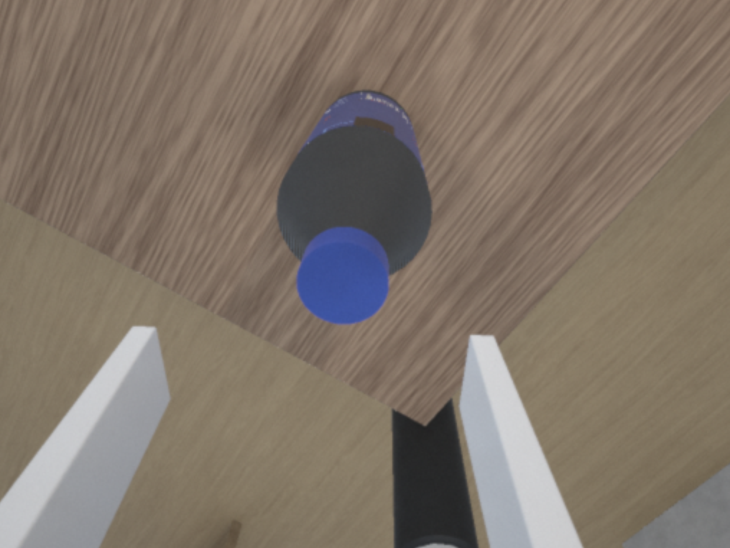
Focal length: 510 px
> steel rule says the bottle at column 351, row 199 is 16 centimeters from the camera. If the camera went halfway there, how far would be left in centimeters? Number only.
8
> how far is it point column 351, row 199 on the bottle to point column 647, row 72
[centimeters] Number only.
22.6
